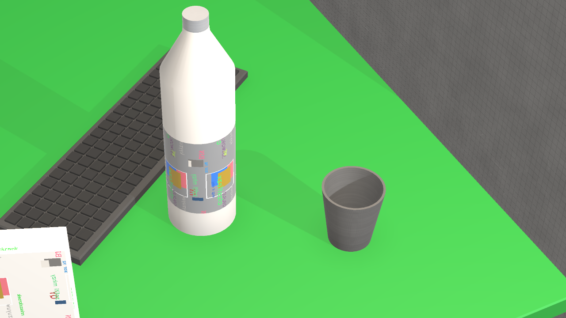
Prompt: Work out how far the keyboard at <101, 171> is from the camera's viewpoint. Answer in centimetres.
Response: 150 cm.

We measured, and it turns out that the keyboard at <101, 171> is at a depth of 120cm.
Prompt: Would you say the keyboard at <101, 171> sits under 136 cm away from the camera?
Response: Yes.

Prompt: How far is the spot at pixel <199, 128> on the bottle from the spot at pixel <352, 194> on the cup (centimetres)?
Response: 19 cm.

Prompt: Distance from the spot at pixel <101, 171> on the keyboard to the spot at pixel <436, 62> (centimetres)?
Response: 45 cm.

